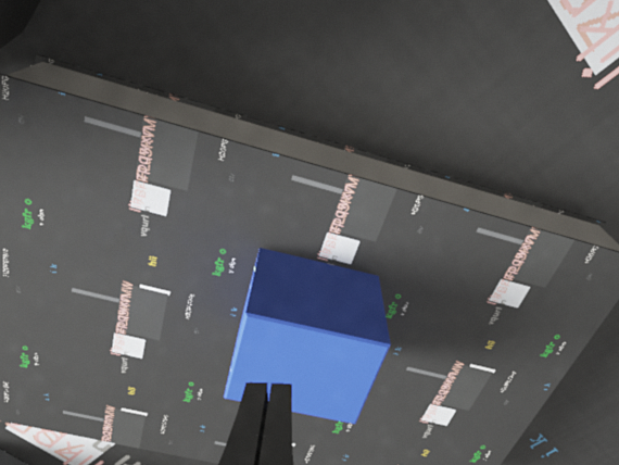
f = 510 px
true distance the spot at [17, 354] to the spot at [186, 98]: 10.3 centimetres
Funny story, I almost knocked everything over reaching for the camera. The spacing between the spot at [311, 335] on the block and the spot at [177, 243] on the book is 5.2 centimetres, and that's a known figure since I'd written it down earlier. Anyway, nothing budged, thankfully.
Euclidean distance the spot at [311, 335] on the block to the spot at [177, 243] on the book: 5.2 centimetres
